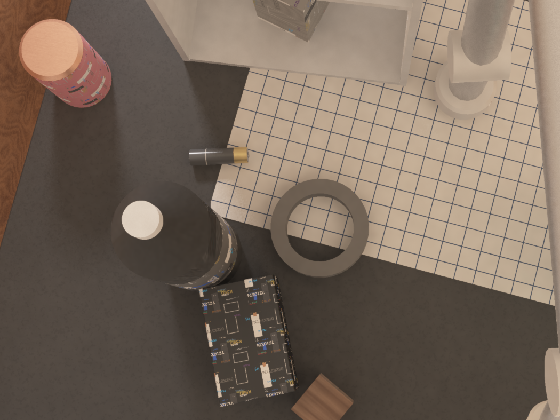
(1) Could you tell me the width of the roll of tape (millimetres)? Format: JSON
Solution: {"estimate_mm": 110}
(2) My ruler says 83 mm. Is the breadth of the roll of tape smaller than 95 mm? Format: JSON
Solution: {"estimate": true}
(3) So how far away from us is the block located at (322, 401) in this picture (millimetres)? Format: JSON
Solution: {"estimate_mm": 759}
